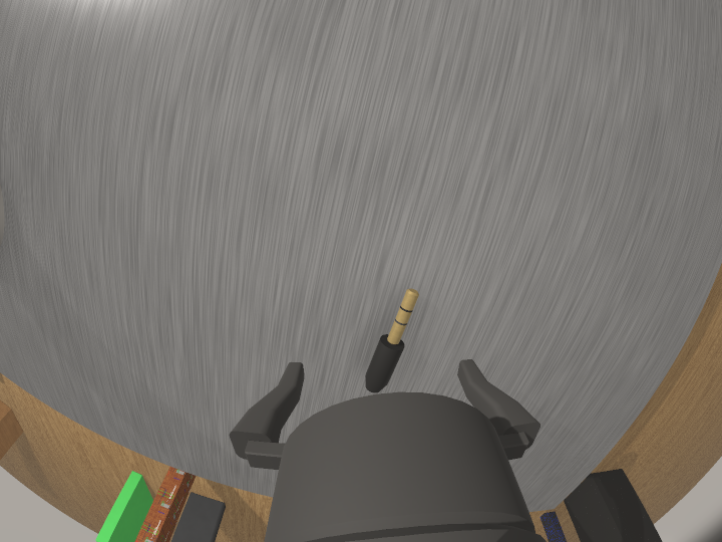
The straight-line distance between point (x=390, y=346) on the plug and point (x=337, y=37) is 14.6 cm.
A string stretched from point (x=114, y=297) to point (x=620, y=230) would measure 30.1 cm.
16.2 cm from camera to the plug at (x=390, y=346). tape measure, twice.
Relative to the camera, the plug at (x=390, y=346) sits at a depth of 16.2 cm.
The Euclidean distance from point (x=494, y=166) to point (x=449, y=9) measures 7.6 cm.
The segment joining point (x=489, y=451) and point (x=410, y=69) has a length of 14.1 cm.
